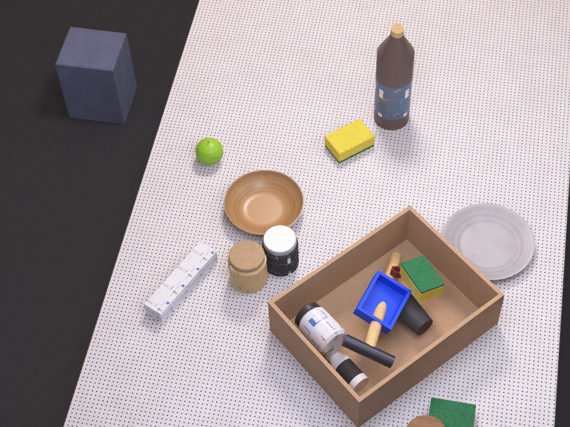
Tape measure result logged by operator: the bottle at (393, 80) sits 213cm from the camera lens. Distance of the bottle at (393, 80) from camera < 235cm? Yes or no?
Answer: Yes
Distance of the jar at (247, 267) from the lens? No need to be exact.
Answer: It's 199cm away.
